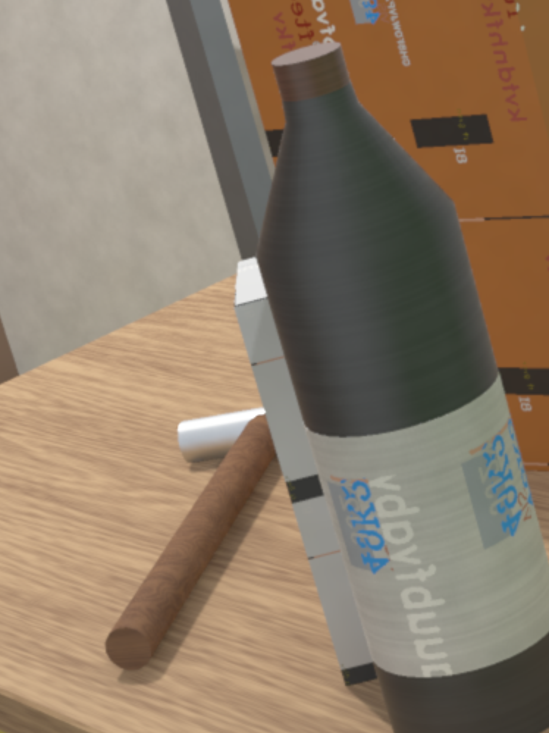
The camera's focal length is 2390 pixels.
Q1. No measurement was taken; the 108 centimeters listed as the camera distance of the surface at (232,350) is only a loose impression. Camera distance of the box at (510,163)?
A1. 125.8 centimeters

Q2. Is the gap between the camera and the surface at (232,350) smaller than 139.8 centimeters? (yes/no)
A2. no

